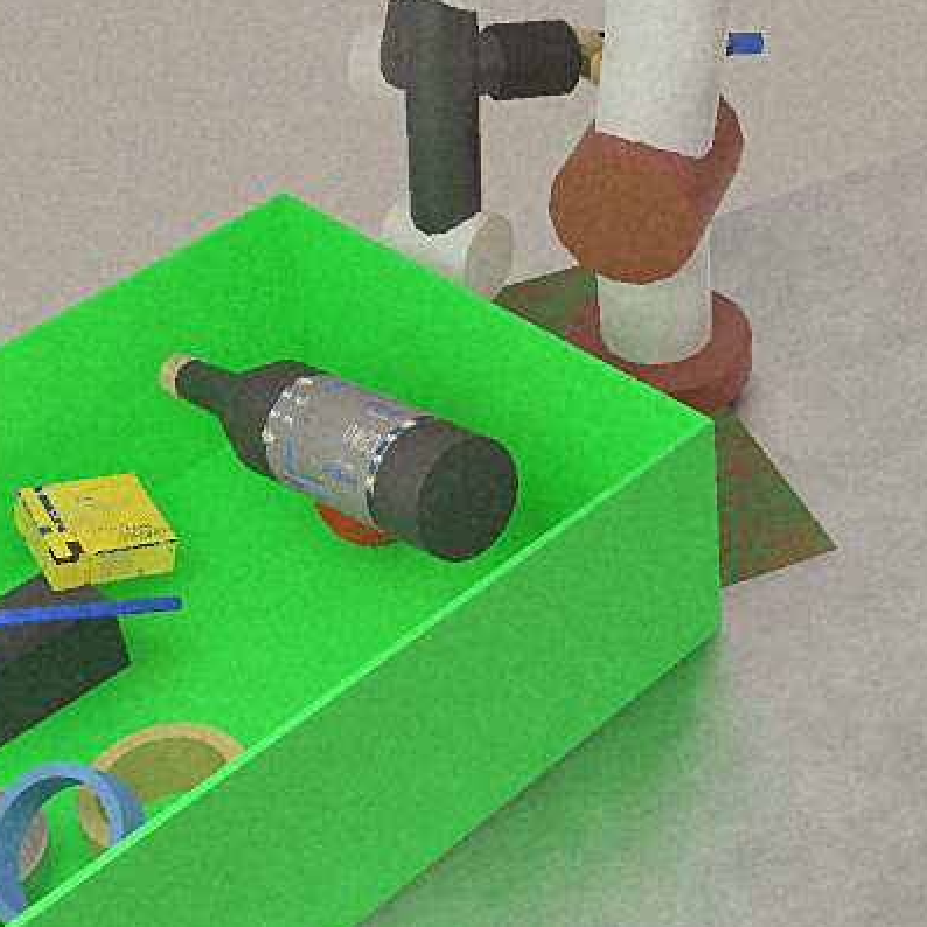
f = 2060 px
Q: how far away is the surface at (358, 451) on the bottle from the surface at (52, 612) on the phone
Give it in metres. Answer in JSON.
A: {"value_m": 0.192}
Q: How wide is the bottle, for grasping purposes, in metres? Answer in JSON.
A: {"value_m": 0.071}
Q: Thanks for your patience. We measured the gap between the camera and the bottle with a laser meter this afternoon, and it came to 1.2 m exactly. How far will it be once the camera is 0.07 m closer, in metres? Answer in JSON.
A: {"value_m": 1.13}
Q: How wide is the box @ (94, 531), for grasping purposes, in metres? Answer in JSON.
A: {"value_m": 0.084}
